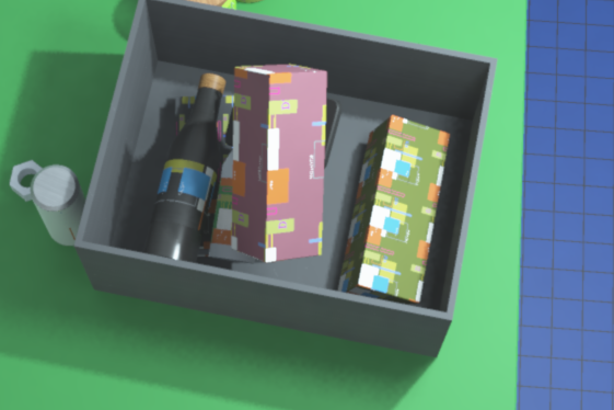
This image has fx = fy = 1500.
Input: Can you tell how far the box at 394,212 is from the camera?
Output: 1.67 meters
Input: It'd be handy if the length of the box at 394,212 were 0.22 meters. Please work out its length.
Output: 0.21 meters
